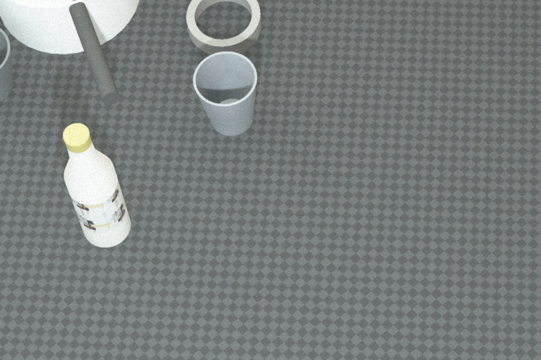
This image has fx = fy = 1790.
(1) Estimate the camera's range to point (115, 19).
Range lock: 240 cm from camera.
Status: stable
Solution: 240 cm.
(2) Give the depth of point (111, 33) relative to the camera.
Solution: 242 cm.
